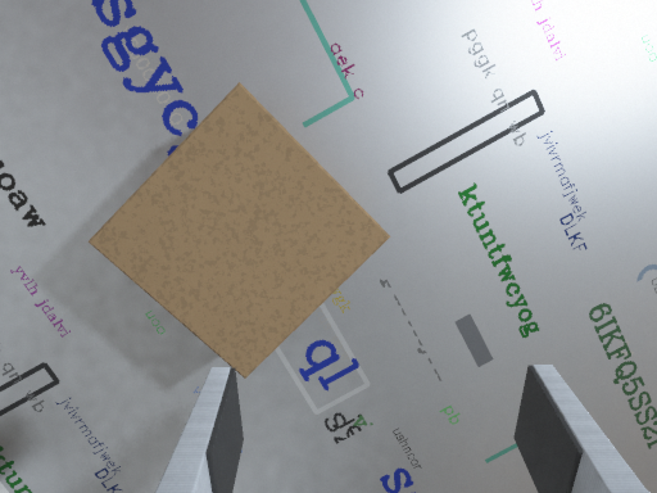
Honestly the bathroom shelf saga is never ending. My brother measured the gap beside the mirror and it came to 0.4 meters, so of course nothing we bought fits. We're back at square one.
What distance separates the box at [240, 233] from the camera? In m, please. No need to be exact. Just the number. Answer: 0.16
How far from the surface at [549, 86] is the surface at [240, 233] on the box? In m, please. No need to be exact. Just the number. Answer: 0.15
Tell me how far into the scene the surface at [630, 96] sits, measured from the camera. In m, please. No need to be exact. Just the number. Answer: 0.21
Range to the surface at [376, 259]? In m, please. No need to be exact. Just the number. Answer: 0.22
